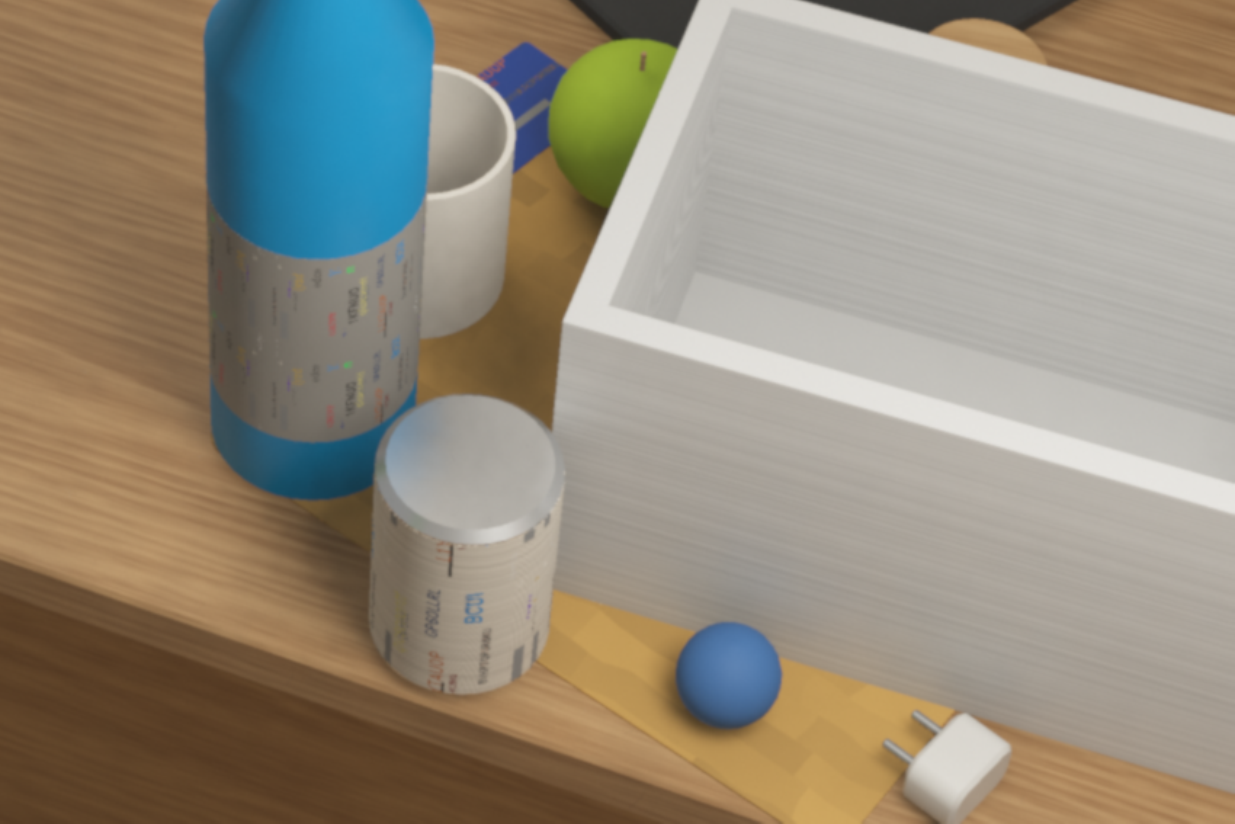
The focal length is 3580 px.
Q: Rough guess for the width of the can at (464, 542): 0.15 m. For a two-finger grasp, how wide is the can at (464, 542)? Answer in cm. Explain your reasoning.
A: Distance ~ 140.4 cm
Opposite edges: (372, 538), (557, 550)
Size in the image = sqrt((557 - 372)**2 + (550 - 538)**2) = 185 px
Actual size = distance * size in the image / focal length = 140.4 * 185 / 3580 = 7.3 cm
